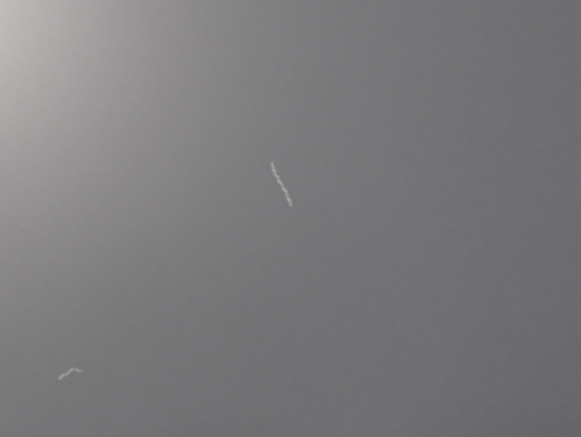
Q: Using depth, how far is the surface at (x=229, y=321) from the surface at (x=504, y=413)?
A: 9.9cm.
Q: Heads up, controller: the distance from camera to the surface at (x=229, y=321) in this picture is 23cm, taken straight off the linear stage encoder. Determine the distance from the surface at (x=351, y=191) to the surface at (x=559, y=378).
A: 9.4cm.
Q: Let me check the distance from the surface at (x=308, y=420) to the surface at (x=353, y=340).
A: 3.1cm.
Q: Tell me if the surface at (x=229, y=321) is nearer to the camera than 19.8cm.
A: No.
